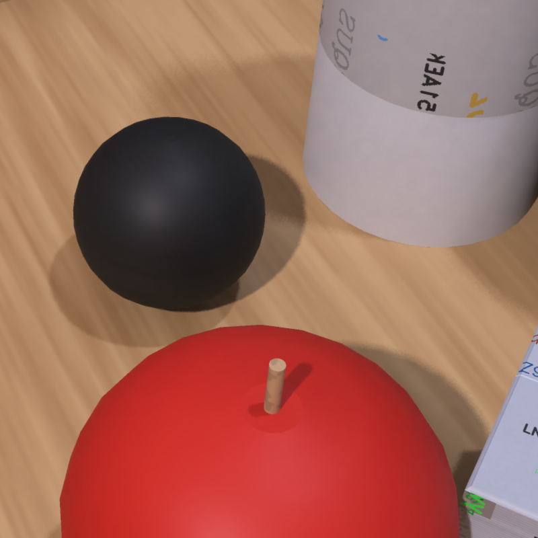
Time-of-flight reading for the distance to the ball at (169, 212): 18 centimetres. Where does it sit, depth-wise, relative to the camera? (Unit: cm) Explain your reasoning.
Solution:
Depth = 18.0 cm (given)
Answer: 18.0 cm
